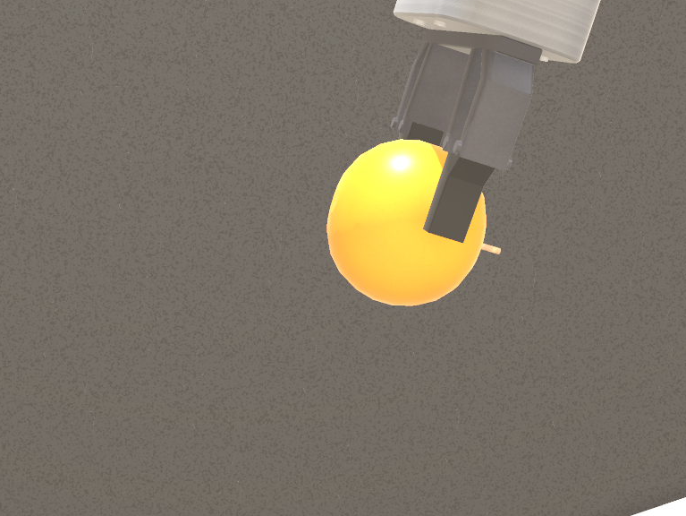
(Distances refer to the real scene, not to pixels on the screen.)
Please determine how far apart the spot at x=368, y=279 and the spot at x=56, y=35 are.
Approximately 222.5 centimetres

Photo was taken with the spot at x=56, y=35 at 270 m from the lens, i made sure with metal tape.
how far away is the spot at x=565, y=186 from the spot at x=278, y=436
Approximately 72.3 centimetres

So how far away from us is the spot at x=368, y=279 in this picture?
Approximately 56.2 centimetres

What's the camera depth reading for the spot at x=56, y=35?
270 m can't be right. It looks like about 268.6 centimetres.

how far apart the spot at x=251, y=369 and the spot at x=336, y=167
Approximately 41.4 centimetres

